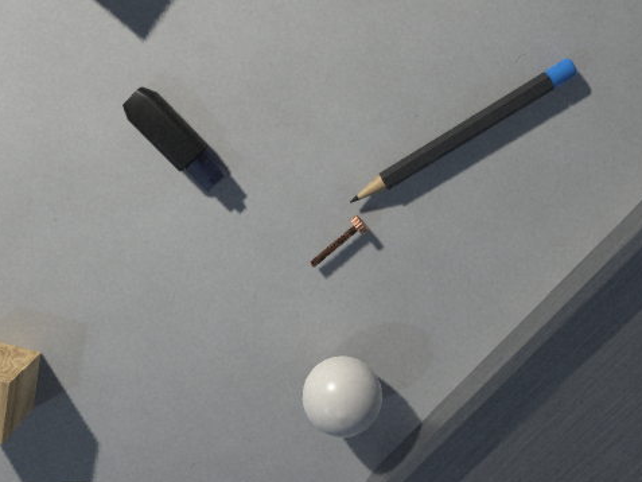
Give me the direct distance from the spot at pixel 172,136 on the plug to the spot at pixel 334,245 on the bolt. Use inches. The Euclidean distance from the spot at pixel 172,136 on the plug to the spot at pixel 334,245 on the bolt measures 3.6 inches.
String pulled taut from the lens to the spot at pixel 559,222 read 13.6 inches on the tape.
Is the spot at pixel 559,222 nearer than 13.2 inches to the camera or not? no
